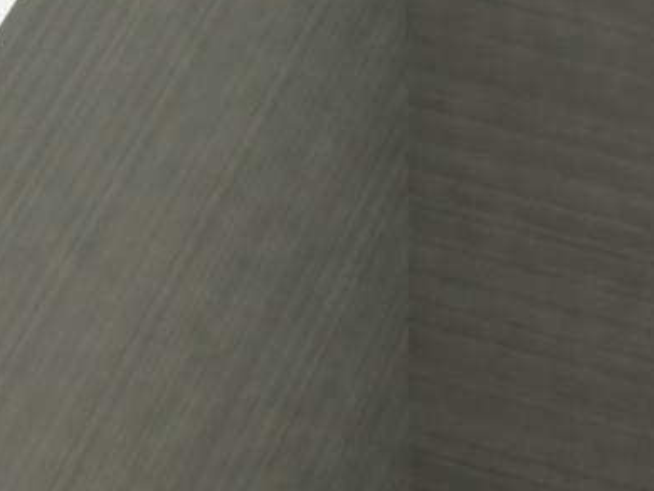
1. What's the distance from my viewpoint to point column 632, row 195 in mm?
395 mm
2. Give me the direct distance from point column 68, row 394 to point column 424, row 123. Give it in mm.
107 mm
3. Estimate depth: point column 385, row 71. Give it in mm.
384 mm
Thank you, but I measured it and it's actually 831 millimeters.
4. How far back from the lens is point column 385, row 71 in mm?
831 mm
